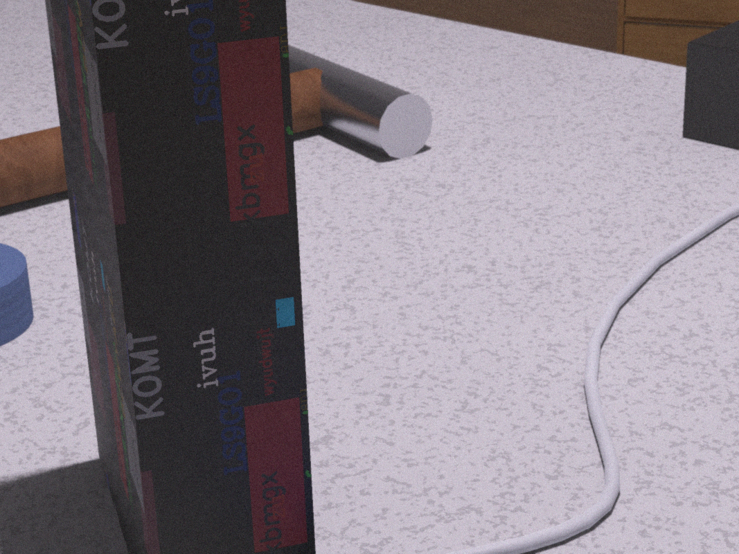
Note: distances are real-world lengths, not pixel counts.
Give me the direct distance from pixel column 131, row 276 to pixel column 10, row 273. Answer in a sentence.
The vector from pixel column 131, row 276 to pixel column 10, row 273 has a length of 8 inches.

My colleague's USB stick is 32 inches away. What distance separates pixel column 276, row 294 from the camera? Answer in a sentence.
Seen from the camera, pixel column 276, row 294 lies at a depth of 13 inches.

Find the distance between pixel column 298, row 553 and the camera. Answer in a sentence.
Pixel column 298, row 553 has a depth from the camera of 14 inches.

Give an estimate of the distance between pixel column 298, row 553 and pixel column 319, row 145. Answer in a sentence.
A string stretched from pixel column 298, row 553 to pixel column 319, row 145 would measure 13 inches.

